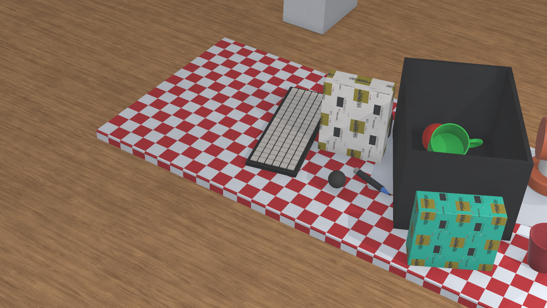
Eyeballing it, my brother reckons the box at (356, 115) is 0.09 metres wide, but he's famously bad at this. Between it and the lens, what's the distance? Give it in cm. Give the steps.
Physical size ≈ 16.8 cm
Endpoints: (321, 109), (389, 123)
Size in the image = √((389 - 321)² + (123 - 109)²) = 69 px
Focal length ≈ 790 px
Depth = focal length × physical size / size in the image = 790 × 16.8 / 69 = 192.3 cm
